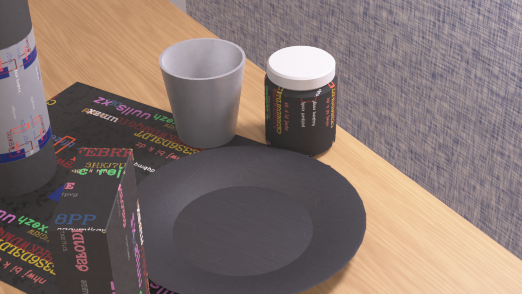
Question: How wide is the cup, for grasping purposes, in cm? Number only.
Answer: 7.6

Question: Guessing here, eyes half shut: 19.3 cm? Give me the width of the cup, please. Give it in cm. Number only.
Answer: 7.6

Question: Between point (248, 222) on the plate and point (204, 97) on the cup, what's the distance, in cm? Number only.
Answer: 13.8

